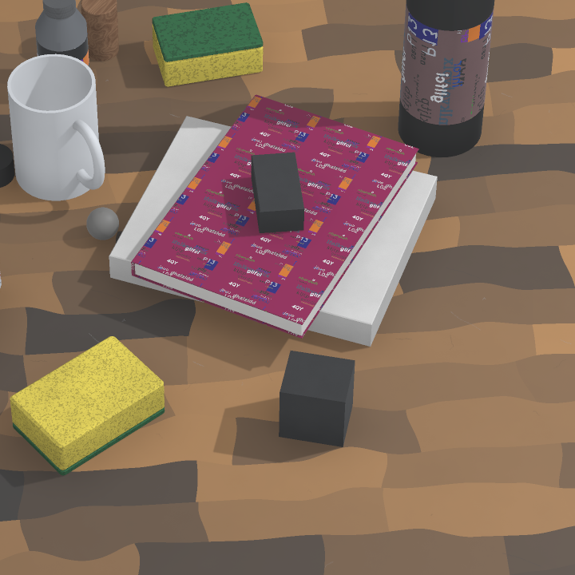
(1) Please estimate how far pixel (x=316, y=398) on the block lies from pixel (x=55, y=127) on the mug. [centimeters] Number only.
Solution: 36
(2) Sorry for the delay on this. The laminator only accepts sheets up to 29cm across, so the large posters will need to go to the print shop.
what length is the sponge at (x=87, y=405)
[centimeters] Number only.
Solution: 12
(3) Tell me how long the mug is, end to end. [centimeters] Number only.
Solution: 13
